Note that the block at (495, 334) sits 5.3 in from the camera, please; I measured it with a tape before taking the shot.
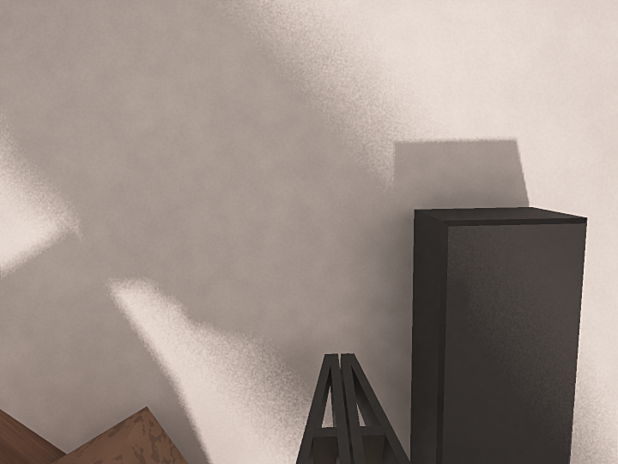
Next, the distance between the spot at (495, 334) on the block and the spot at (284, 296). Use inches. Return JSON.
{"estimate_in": 2.8}
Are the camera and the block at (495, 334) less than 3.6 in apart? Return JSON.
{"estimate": false}
